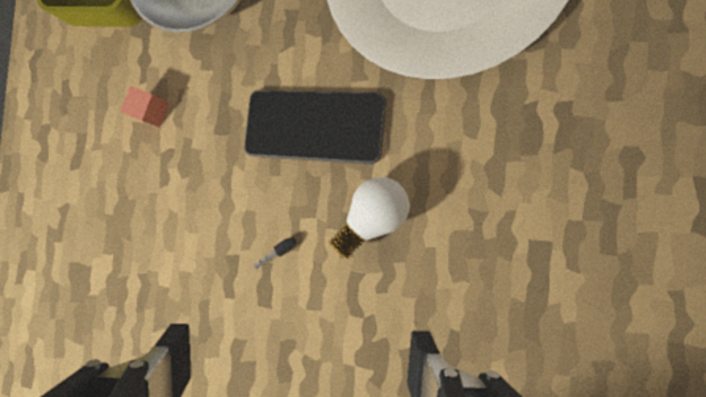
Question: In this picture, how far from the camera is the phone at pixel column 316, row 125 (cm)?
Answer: ~43.6 cm

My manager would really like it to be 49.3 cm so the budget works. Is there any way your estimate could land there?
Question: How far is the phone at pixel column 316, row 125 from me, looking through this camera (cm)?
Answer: ~43.6 cm

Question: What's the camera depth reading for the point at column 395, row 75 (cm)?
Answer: ~43.2 cm

